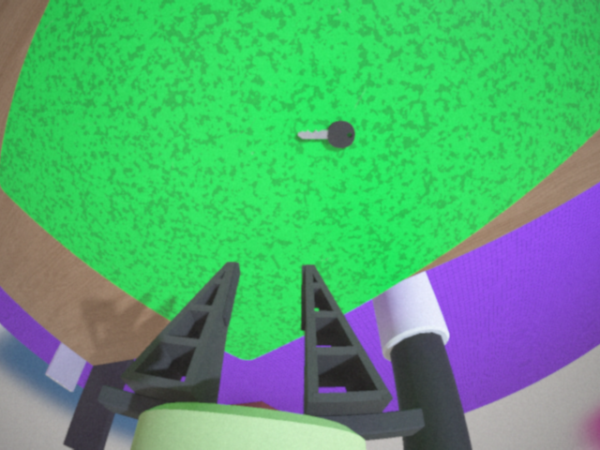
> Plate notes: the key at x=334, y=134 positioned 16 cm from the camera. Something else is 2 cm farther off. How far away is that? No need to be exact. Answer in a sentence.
That comes to 18 cm.
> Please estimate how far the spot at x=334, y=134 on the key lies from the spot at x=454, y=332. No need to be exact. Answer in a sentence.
It comes to 164 cm.
